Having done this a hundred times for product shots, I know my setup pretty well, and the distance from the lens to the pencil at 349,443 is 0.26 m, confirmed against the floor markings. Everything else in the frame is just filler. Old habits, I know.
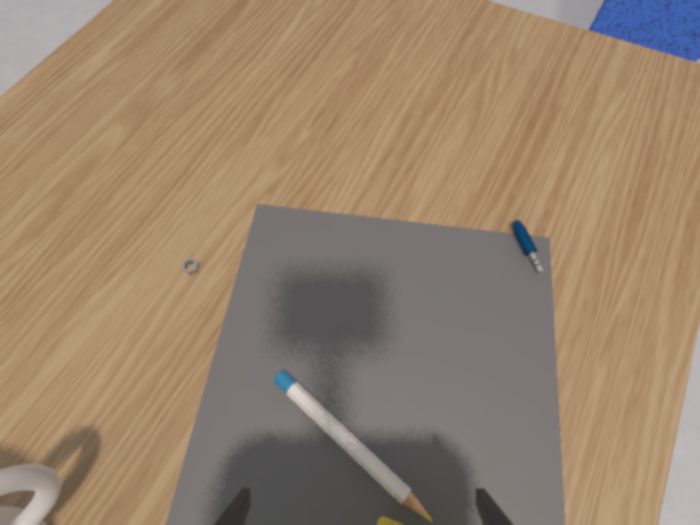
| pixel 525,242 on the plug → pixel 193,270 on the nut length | 0.249 m |
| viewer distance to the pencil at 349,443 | 0.26 m |
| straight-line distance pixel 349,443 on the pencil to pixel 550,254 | 0.202 m |
